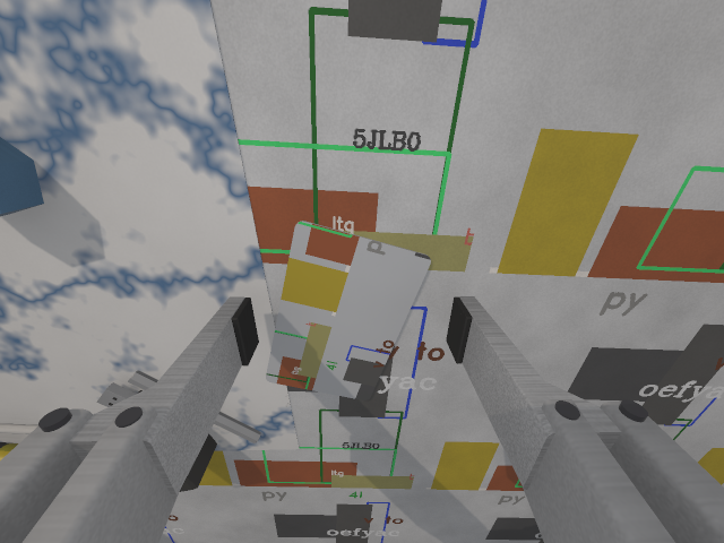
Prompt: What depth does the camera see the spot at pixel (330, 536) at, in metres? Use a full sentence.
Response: In camera coordinates, the spot at pixel (330, 536) has a depth of 0.218 m.

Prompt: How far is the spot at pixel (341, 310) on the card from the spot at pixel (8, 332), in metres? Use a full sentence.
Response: Measured in 3D, the distance from the spot at pixel (341, 310) on the card to the spot at pixel (8, 332) is 0.149 m.

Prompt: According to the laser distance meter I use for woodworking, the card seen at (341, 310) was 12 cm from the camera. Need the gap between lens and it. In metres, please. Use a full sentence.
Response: The depth of the card seen at (341, 310) is 0.12 m.

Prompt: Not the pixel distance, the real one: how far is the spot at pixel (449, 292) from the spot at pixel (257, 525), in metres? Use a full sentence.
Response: The distance from the spot at pixel (449, 292) to the spot at pixel (257, 525) is 0.233 m.

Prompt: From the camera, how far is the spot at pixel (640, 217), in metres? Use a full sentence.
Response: The distance between the lens and the spot at pixel (640, 217) is 0.104 m.

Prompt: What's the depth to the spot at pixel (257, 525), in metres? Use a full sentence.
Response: The distance between the lens and the spot at pixel (257, 525) is 0.209 m.

